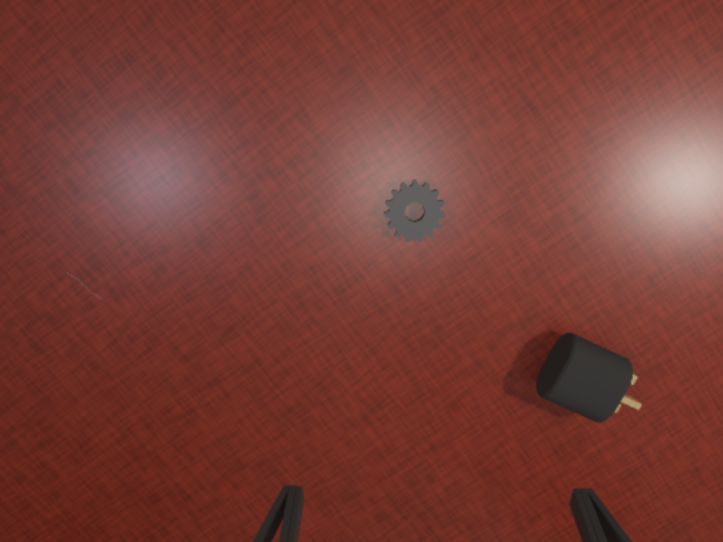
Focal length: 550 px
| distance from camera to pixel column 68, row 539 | 40.2 cm. |
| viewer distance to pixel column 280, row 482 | 38.7 cm. |
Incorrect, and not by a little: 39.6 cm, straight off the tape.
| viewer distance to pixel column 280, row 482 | 39.6 cm. |
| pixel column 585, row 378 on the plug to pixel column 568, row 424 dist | 5.8 cm. |
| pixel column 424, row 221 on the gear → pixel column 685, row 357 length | 20.5 cm. |
